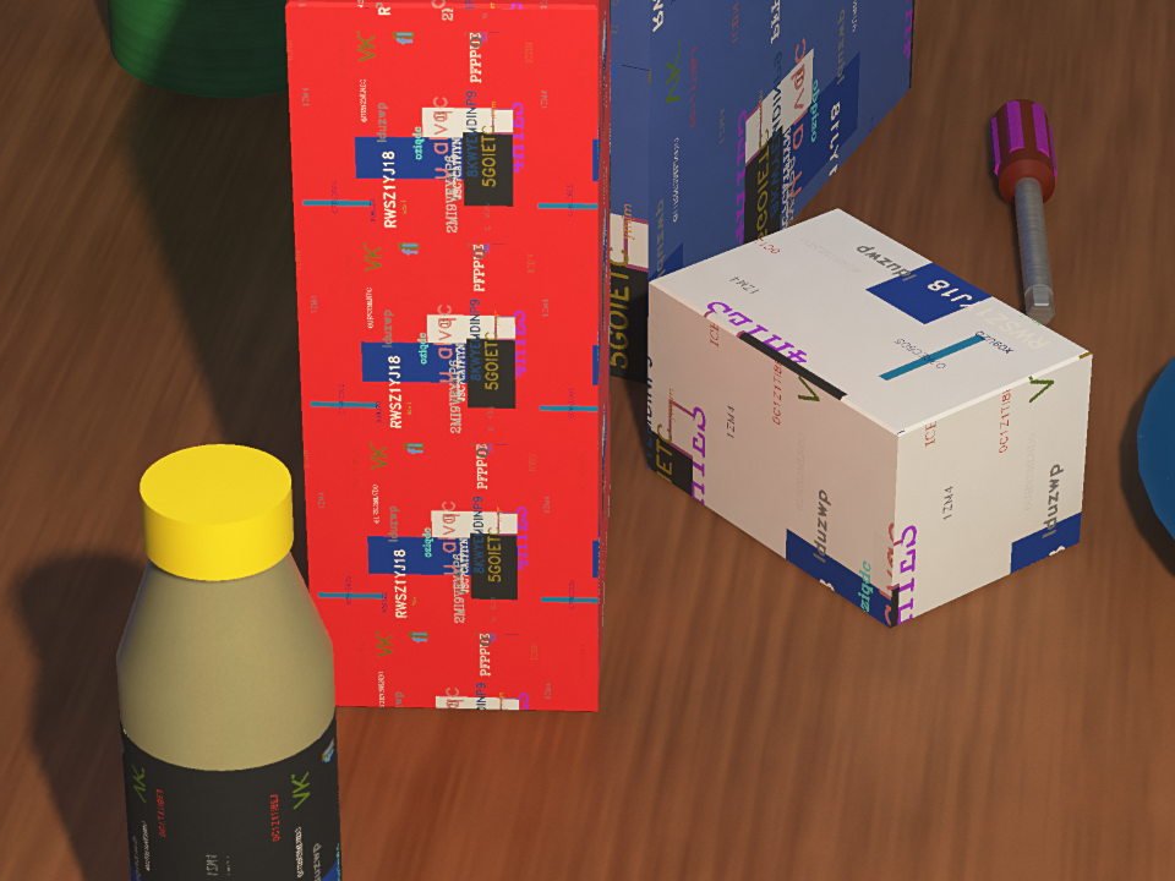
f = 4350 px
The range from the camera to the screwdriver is 120.8 centimeters.
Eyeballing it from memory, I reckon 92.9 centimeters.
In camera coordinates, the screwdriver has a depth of 120.8 centimeters.
